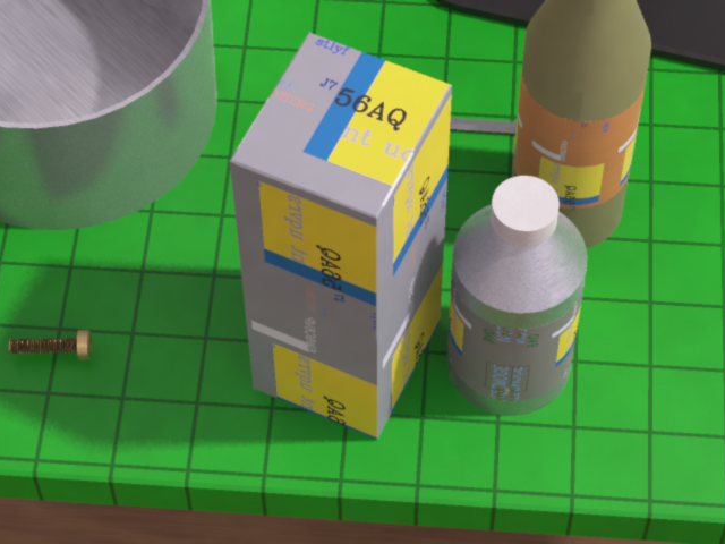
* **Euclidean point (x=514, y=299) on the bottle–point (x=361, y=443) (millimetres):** 128
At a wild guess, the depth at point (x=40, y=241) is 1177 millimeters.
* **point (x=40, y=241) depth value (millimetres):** 1096
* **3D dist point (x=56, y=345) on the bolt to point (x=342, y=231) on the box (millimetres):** 229
